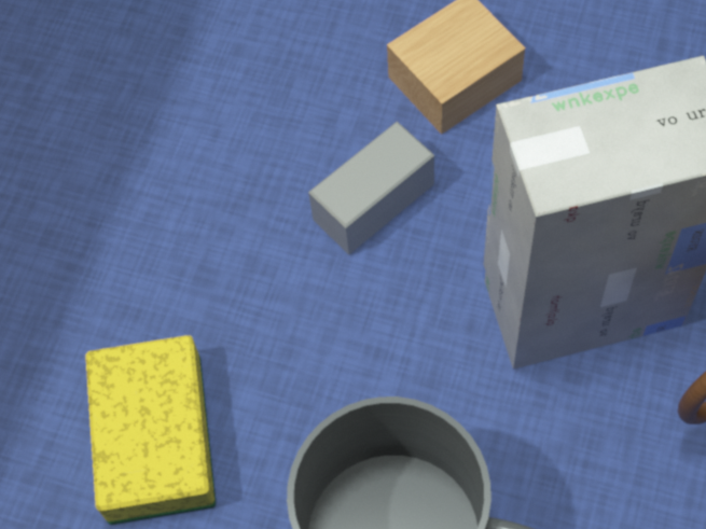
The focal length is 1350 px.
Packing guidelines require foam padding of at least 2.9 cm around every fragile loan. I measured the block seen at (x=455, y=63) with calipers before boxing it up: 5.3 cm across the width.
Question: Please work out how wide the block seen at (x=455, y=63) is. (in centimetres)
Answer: 5.3 centimeters

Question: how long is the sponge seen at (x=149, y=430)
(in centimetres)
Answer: 6.9 centimeters

